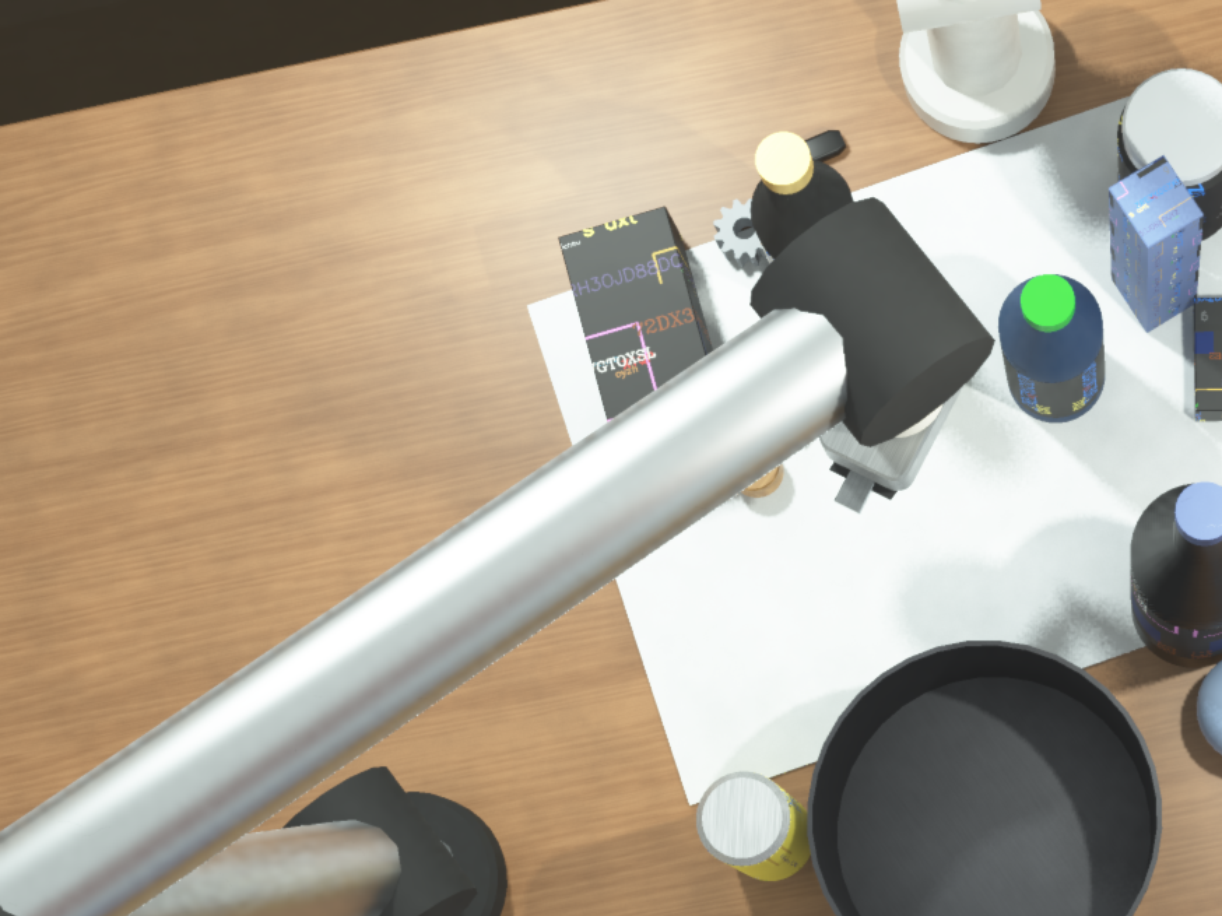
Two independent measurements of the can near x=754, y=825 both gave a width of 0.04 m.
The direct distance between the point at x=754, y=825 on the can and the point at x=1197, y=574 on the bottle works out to 0.23 m.
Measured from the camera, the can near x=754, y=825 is 1.27 m away.
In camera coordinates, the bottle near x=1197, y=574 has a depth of 1.2 m.
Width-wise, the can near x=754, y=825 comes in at 0.04 m.
